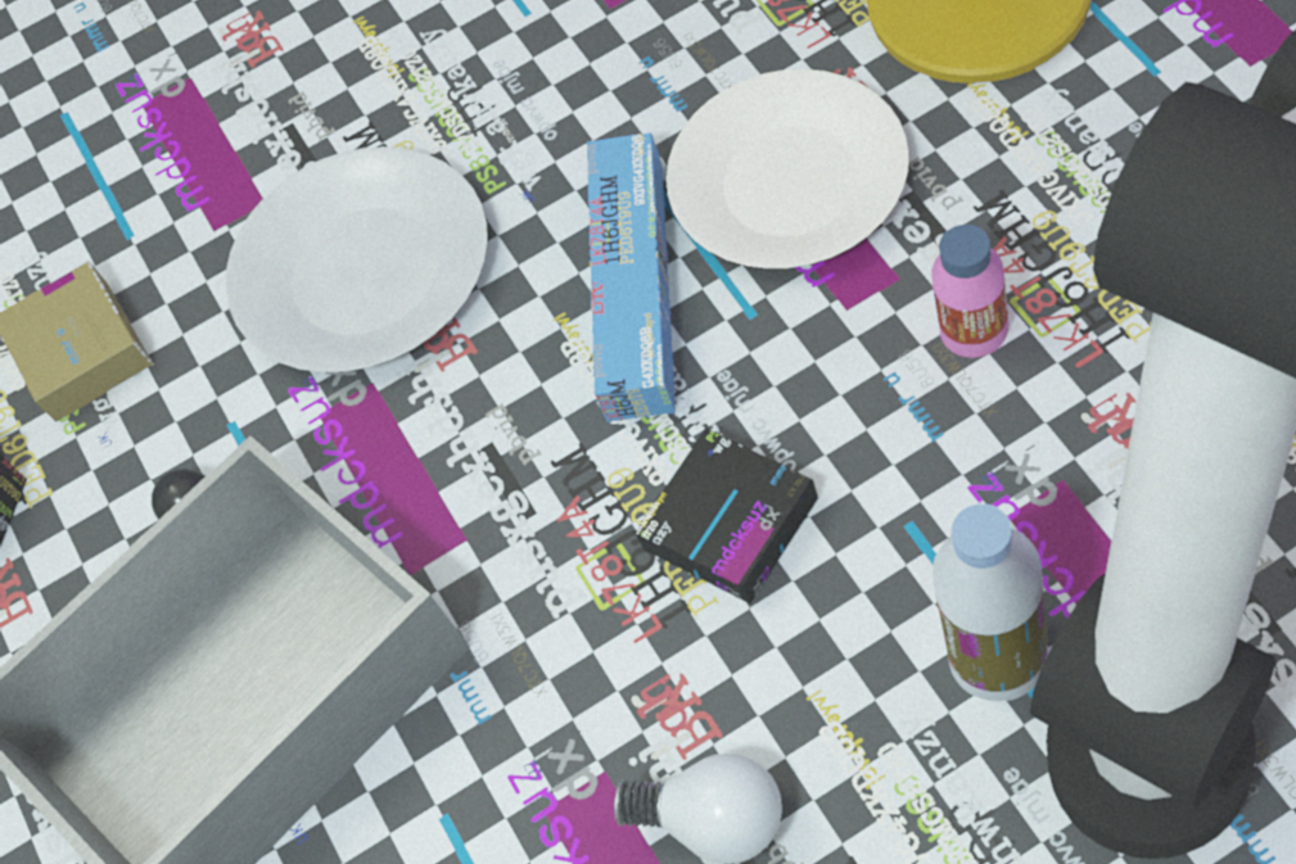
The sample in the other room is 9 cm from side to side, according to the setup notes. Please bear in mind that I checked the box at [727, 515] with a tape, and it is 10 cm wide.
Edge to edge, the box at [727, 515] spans 10 cm.
